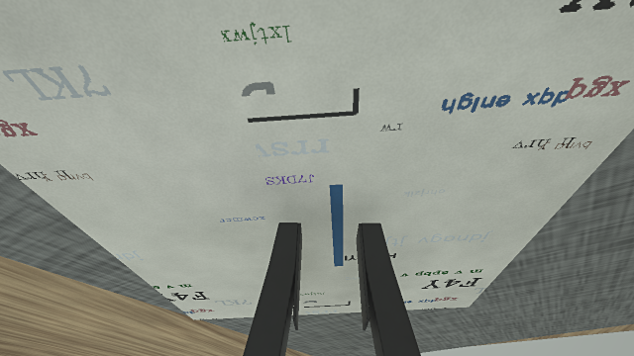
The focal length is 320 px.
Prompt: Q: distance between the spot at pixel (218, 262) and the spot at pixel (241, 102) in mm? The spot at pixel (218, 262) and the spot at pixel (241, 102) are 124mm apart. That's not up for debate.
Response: 124mm, as you mentioned.

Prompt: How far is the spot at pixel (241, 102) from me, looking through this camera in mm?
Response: 104mm.

